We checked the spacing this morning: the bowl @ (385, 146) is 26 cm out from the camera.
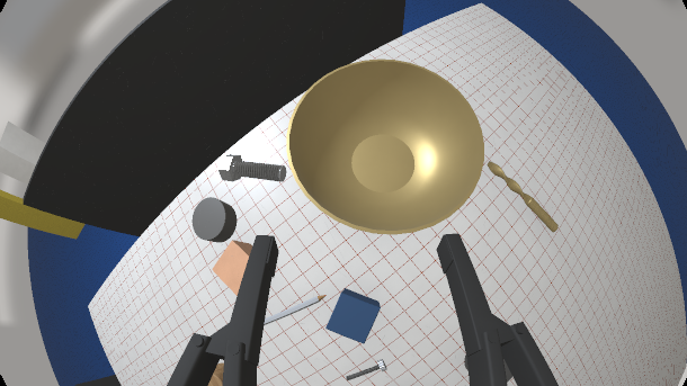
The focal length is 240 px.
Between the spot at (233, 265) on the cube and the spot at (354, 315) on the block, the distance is 12 cm.
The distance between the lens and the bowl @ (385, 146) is 26 cm.
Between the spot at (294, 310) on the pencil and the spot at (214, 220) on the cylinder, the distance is 13 cm.
